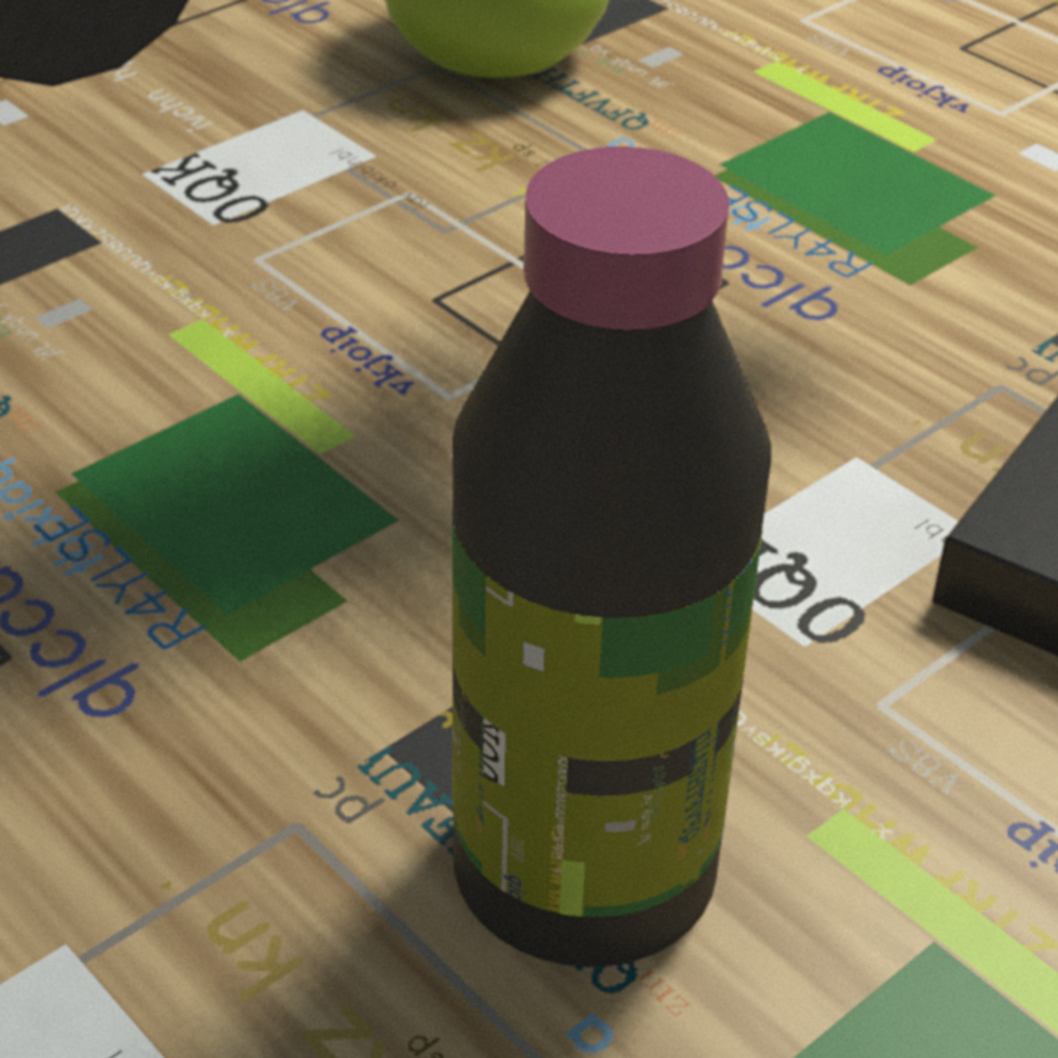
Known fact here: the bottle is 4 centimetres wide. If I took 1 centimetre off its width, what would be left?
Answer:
That would be 3 centimetres.
